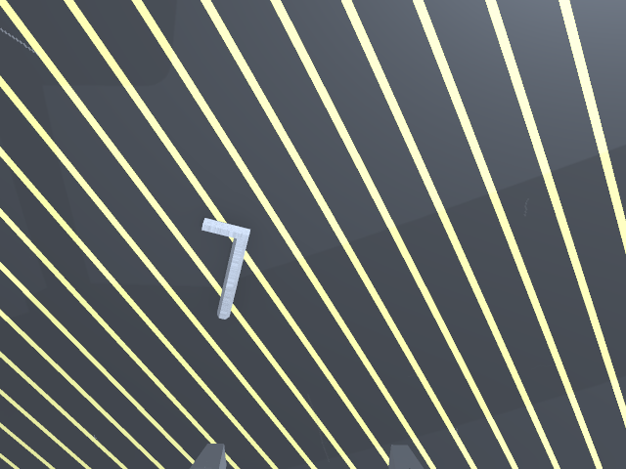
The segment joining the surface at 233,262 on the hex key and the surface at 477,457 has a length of 17cm.
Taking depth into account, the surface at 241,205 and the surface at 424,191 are 7cm apart.
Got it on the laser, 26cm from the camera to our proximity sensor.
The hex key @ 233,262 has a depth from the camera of 22cm.
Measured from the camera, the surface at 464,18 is 17cm away.
